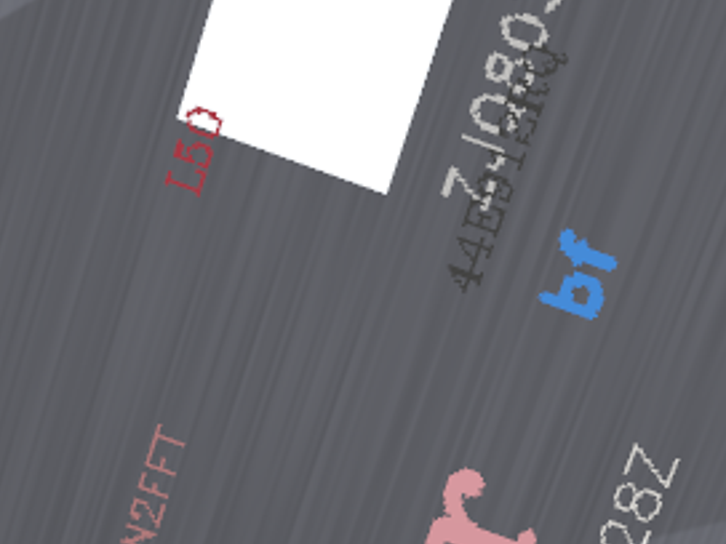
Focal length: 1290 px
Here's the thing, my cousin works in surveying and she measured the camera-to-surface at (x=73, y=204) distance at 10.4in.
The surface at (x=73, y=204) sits 10.4in from the camera.
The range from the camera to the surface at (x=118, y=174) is 10.3in.
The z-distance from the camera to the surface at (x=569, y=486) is 10in.
